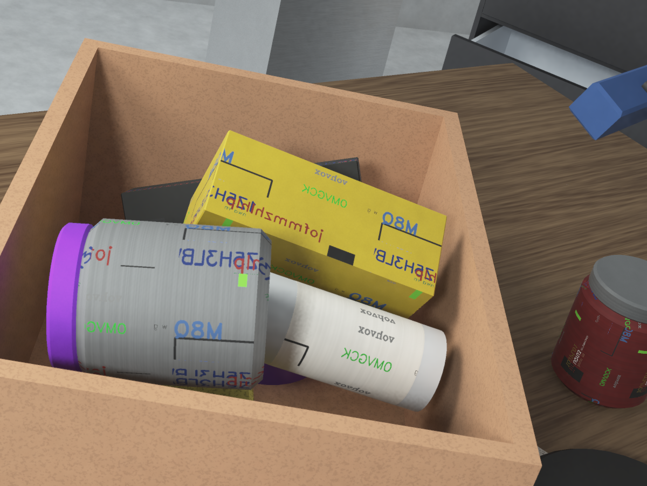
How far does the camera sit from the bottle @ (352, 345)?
0.633 metres from the camera.
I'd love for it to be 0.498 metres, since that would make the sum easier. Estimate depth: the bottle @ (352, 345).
About 0.633 metres from the camera.
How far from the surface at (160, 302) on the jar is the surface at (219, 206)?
Somewhere around 0.128 metres.
